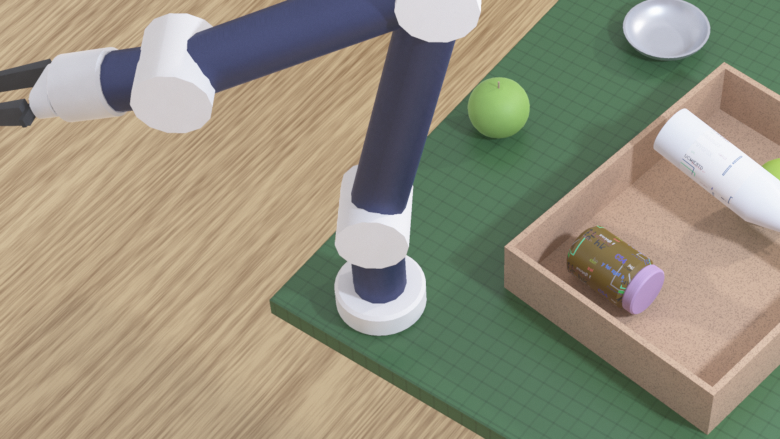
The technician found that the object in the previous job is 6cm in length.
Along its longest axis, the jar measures 11cm.
